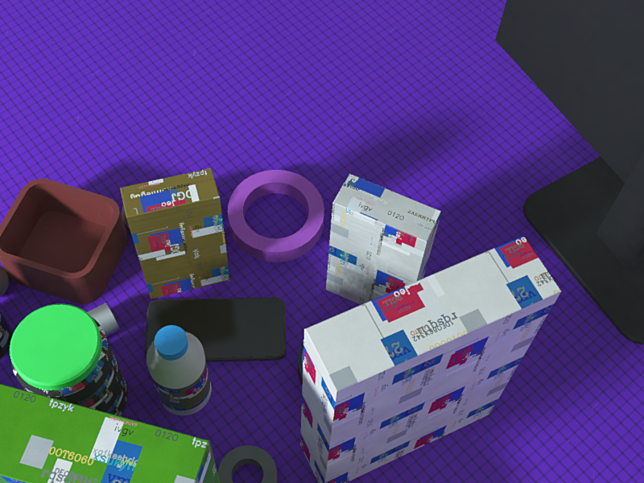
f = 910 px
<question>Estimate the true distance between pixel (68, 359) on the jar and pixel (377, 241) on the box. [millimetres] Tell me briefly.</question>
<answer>Estimated: 308 mm.</answer>
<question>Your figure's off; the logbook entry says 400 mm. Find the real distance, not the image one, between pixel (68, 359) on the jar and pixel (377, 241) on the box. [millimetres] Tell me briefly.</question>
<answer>Using the given value, 400 mm.</answer>
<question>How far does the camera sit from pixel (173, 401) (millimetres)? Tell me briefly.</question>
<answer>1178 mm from the camera.</answer>
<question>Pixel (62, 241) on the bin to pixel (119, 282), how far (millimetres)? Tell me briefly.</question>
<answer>Straight line: 112 mm.</answer>
